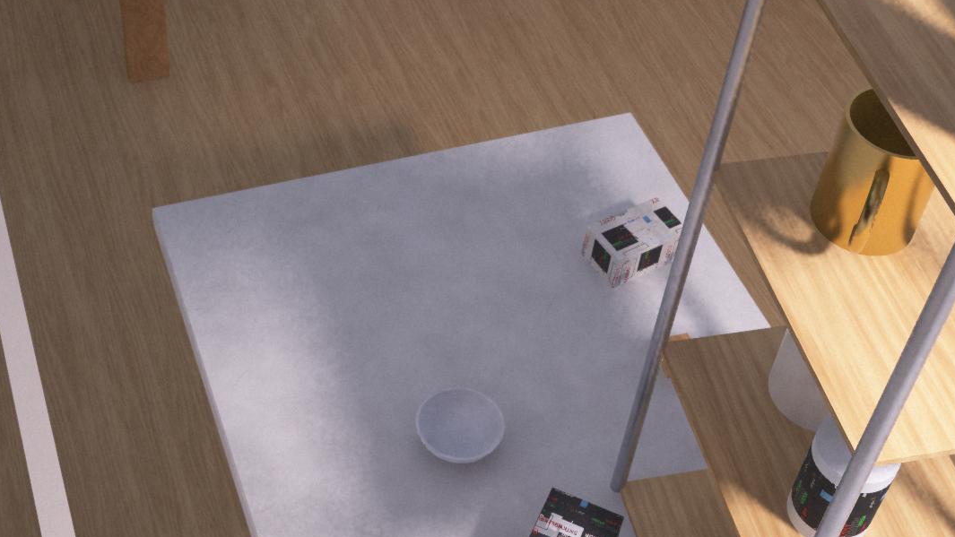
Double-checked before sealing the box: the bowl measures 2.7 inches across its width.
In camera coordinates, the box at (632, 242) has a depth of 53.8 inches.
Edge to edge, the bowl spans 2.7 inches.
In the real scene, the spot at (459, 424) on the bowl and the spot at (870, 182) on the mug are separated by 19.3 inches, point to point.
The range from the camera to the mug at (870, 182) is 34.3 inches.
